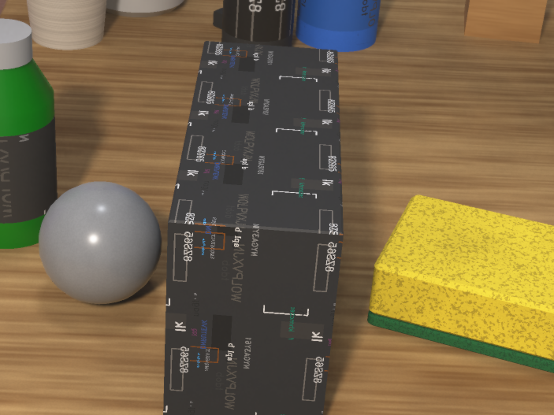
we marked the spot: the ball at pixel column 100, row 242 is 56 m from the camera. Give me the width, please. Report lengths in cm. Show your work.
56 m can't be right, so I'll go by the picture.
Distance: about 55.6 cm
Opposite edges: (39, 242), (161, 242)
Apparent size = 161 - 39 = 122 px
Focal length: about 1230 px
Actual size = distance * apparent size / focal length = 55.6 * 122 / 1230 = 5.5 cm
